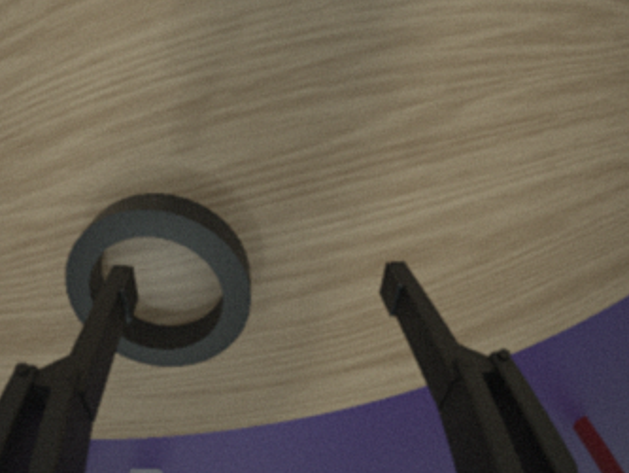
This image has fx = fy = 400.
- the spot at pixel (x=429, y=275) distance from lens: 25.3 cm
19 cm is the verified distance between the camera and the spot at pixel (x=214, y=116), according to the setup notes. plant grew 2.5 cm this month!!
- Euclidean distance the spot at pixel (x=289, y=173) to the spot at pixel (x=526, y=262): 18.8 cm
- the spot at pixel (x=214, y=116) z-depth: 19 cm
